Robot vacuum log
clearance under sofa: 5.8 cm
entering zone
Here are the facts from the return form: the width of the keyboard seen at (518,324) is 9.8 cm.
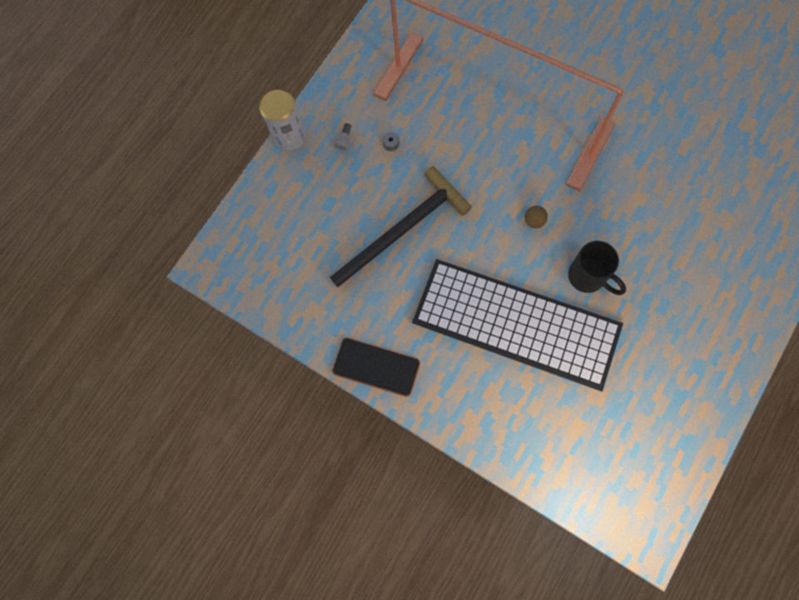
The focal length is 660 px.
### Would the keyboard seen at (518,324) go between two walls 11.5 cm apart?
yes

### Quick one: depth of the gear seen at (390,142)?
99.1 cm

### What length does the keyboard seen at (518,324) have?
26.9 cm

